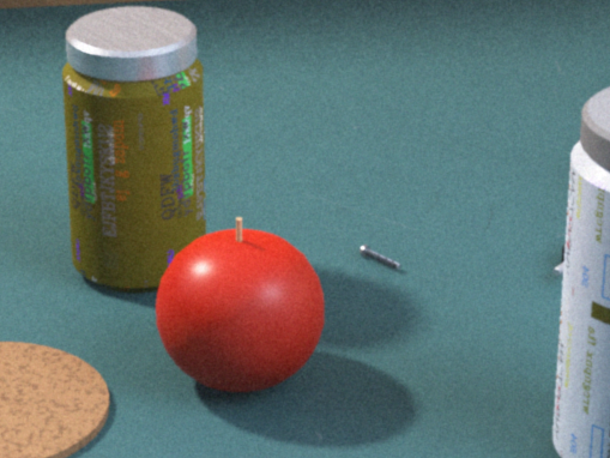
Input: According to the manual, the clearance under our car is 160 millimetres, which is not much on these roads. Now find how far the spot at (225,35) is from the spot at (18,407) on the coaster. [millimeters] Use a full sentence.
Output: The vector from the spot at (18,407) on the coaster to the spot at (225,35) has a length of 431 millimetres.
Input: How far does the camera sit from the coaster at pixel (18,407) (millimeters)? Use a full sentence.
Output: The coaster at pixel (18,407) is at a depth of 891 millimetres.
